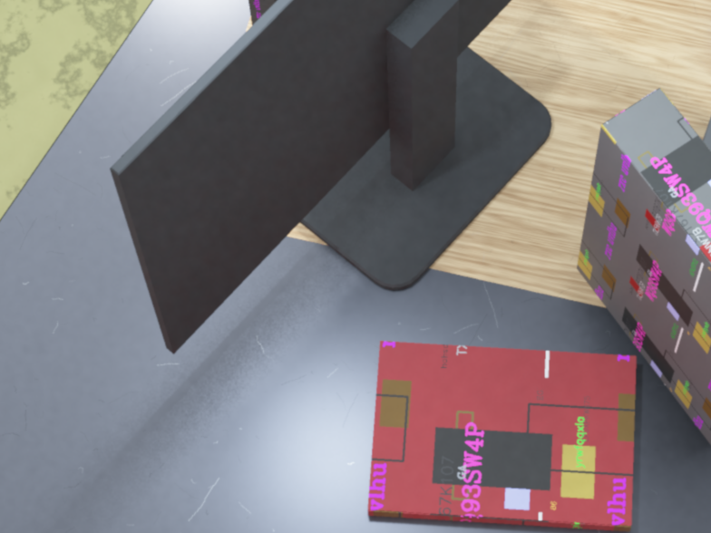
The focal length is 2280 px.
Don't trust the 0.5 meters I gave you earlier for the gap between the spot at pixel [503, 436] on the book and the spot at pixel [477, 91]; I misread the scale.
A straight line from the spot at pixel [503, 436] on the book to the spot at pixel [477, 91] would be 0.3 meters long.
